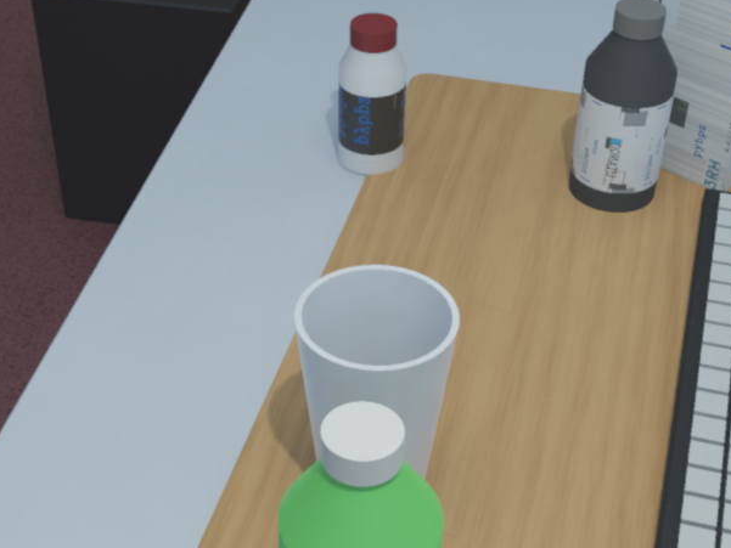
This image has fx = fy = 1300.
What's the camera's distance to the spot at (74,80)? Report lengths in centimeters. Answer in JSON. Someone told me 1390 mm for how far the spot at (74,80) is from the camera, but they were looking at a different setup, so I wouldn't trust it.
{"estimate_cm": 186.4}

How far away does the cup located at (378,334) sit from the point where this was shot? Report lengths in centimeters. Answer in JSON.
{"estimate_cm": 62.7}

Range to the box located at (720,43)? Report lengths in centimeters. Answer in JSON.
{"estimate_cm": 80.1}

